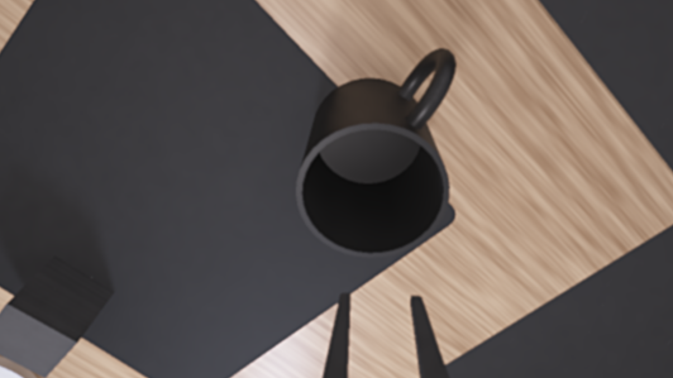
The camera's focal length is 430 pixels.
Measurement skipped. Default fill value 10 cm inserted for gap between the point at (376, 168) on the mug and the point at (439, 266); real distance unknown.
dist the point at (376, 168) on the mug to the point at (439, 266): 10.3 cm
